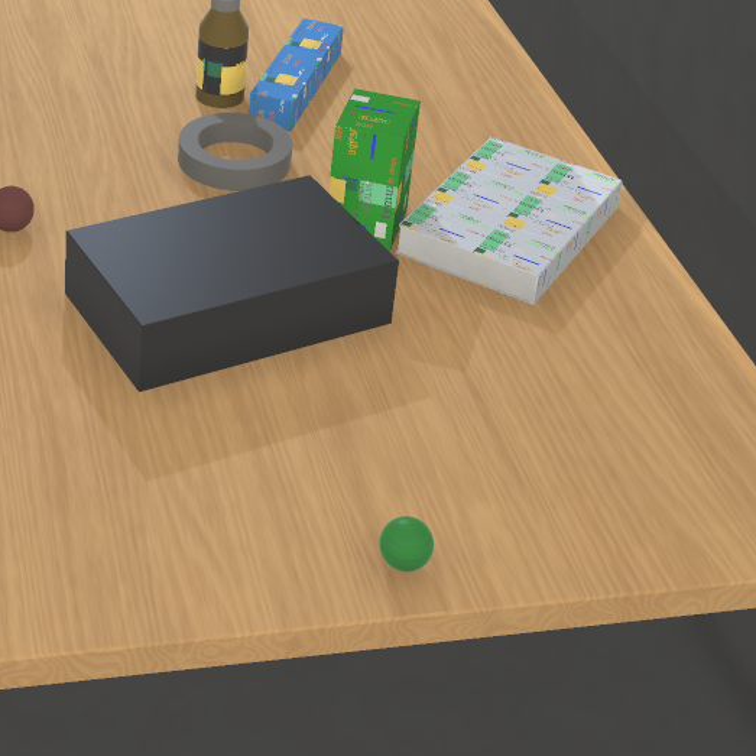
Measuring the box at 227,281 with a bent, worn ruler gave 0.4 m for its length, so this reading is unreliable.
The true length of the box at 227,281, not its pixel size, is 0.3 m.
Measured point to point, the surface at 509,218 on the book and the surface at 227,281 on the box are 0.3 m apart.
